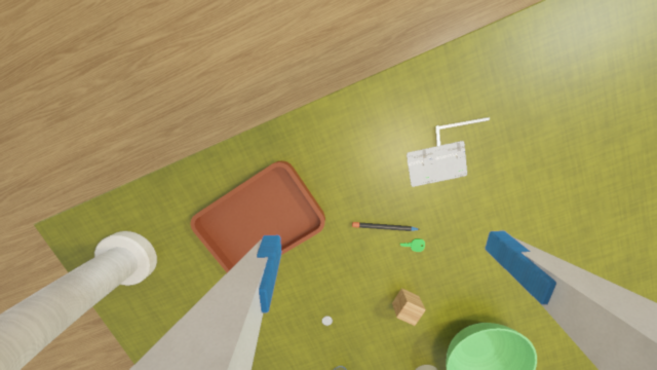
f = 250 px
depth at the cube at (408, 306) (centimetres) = 40.7
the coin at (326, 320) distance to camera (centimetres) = 45.3
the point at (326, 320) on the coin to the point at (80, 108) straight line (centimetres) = 158.7
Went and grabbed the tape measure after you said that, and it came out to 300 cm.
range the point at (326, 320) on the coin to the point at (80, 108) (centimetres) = 300
